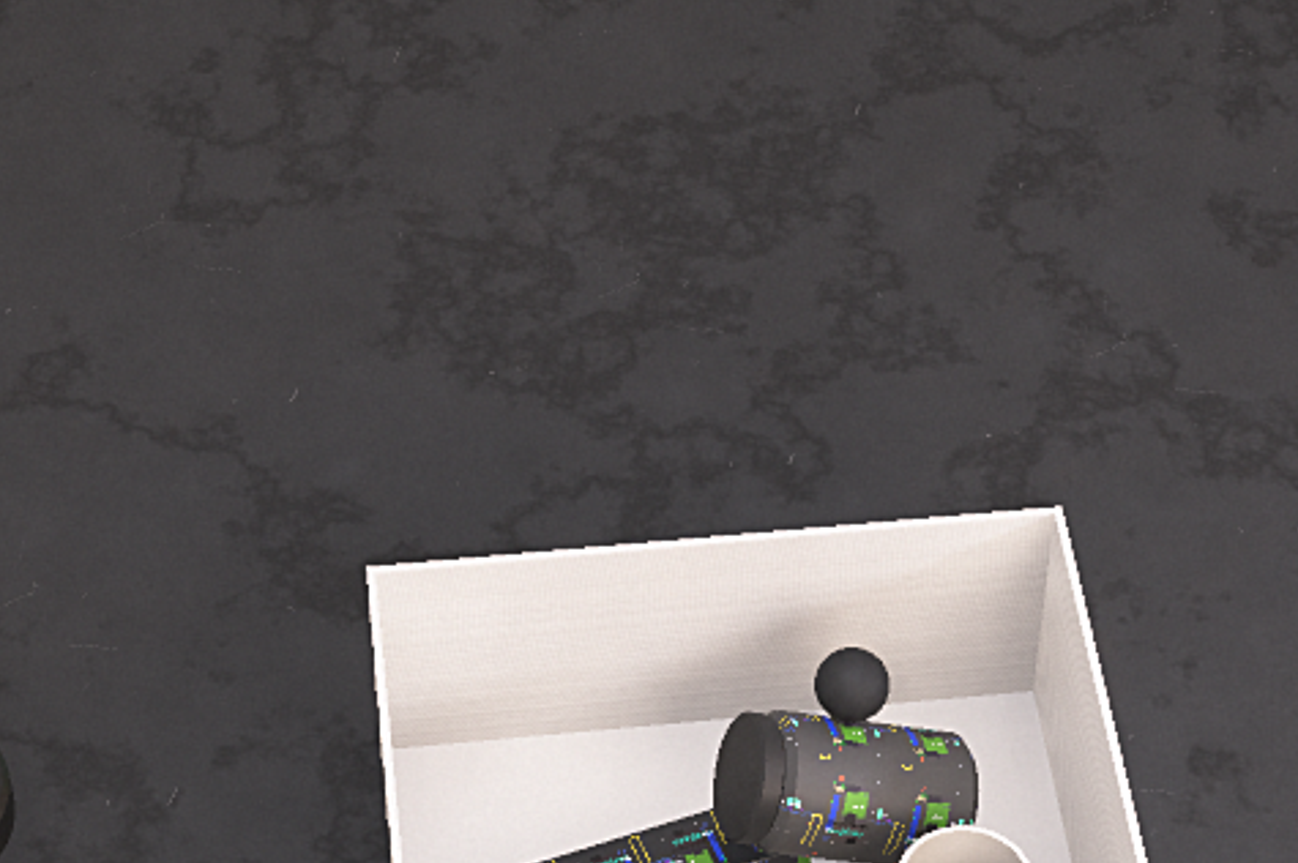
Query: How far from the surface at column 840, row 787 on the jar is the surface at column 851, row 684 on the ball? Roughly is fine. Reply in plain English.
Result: Close to 6 centimetres.
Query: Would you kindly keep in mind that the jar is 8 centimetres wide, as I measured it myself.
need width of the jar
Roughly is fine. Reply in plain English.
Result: 8 centimetres wide.
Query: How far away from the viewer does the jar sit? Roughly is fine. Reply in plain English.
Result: 239 centimetres.
